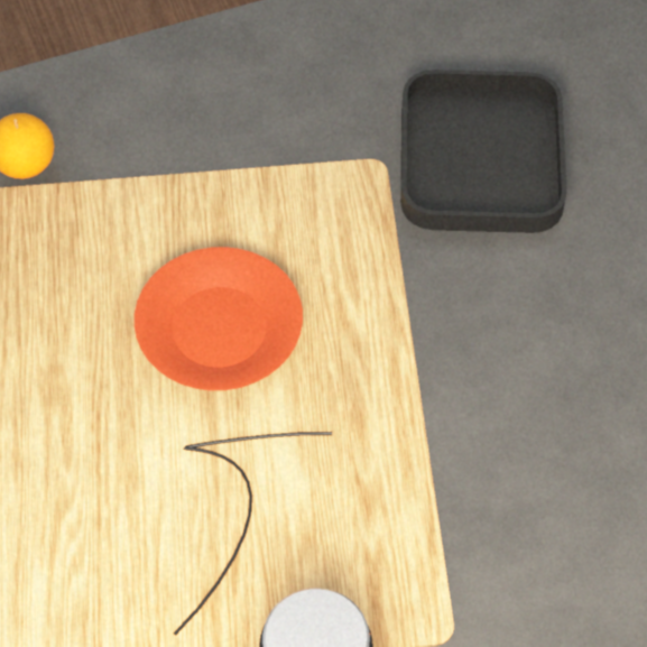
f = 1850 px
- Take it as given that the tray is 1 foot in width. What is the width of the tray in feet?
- 1 foot.
